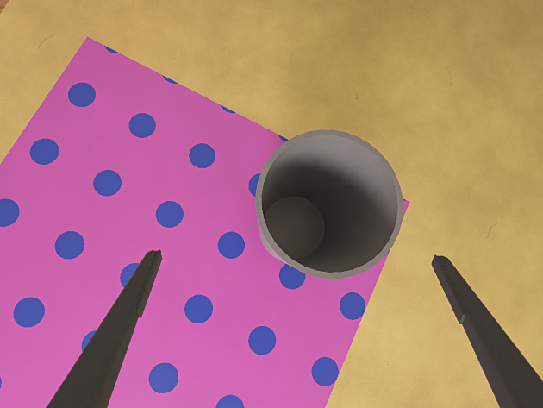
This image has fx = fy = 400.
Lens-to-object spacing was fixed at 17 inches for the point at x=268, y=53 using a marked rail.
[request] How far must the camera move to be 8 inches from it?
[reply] Going by the figure you gave, it's 9 inches.
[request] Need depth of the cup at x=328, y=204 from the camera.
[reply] The camera is 15 inches from the cup at x=328, y=204.
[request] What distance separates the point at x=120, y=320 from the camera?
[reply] The camera is 6 inches from the point at x=120, y=320.
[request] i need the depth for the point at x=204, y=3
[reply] The camera is 17 inches from the point at x=204, y=3.
